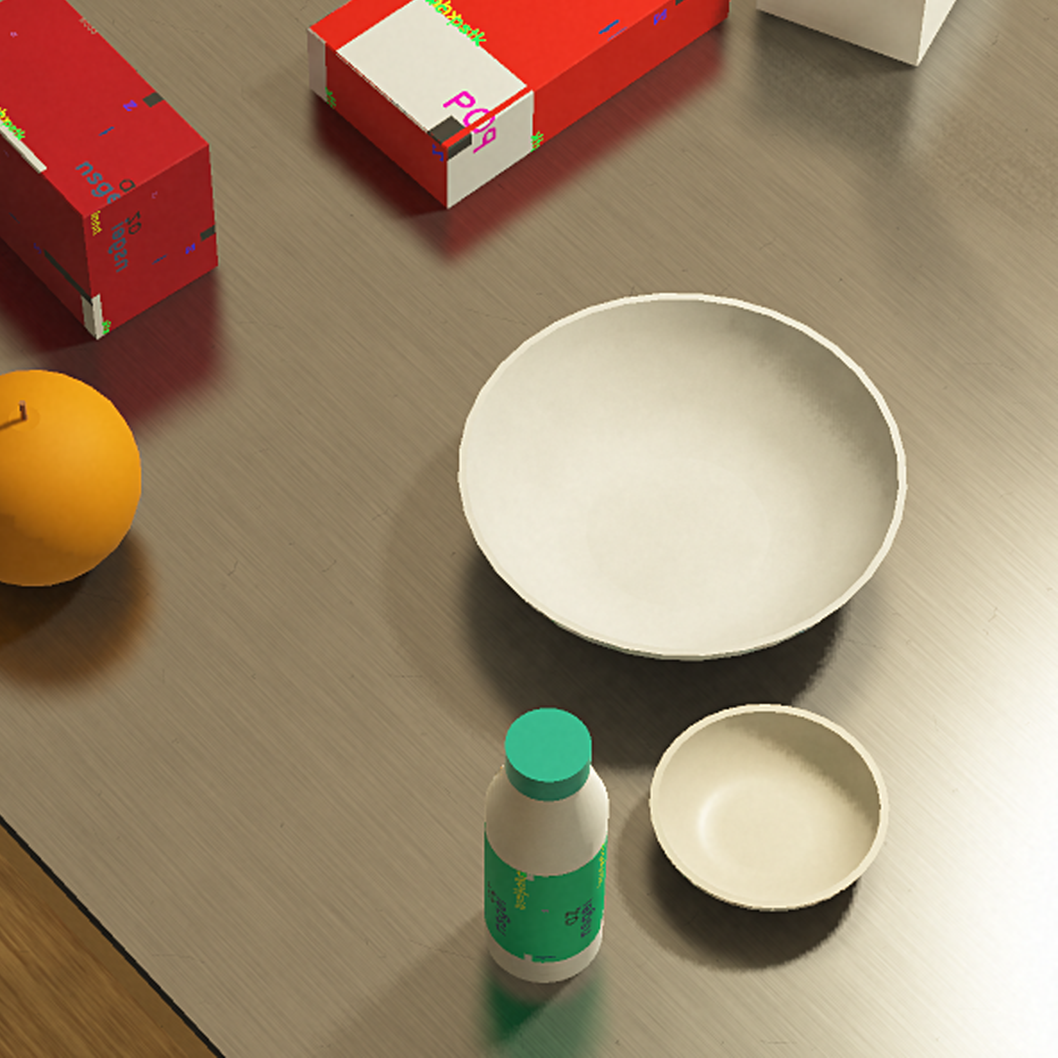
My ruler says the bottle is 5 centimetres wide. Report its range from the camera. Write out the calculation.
True size ≈ 5.0 cm (as stated)
Endpoints: (485, 845), (606, 845)
Apparent size = 606 − 485 = 121 px
Focal length ≈ 4290 px
Depth = focal length × true size ÷ apparent size = 4290 × 5.0 ÷ 121 = 177.3 cm
